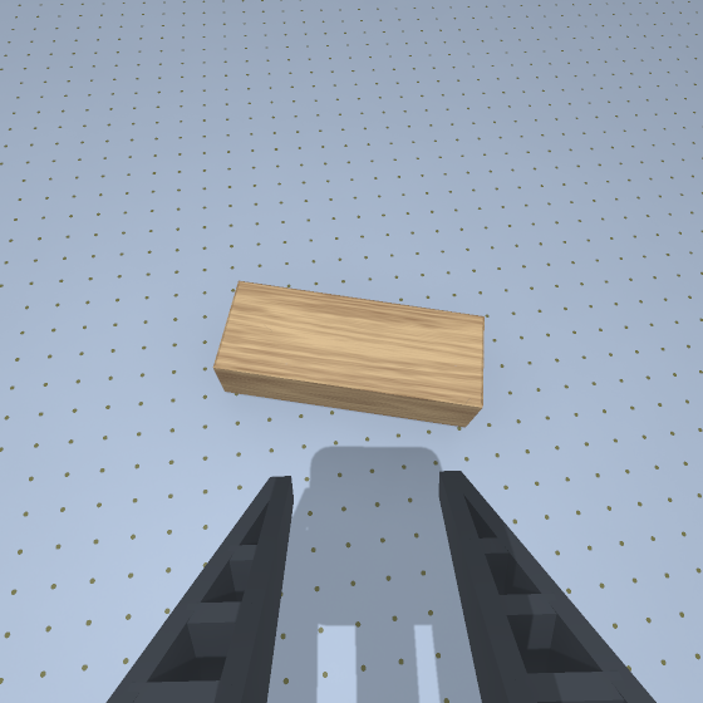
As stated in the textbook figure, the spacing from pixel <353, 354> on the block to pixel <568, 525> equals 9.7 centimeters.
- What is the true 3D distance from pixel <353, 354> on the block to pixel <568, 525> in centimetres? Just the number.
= 9.7
